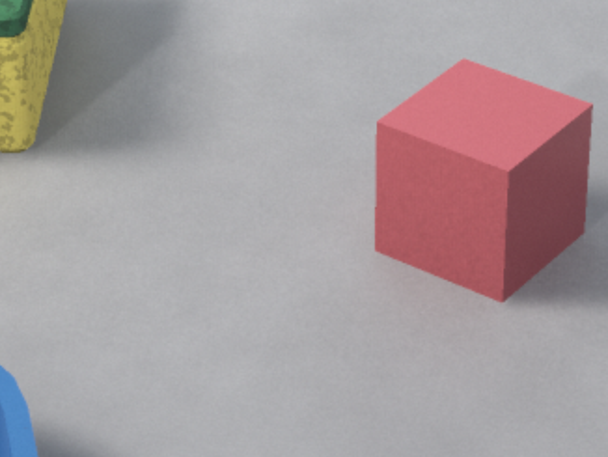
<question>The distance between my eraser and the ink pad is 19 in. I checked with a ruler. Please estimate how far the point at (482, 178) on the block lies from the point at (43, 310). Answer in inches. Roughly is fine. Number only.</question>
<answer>4</answer>
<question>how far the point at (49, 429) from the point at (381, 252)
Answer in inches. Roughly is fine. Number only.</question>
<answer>4</answer>
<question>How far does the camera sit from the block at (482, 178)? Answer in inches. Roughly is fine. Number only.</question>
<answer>21</answer>
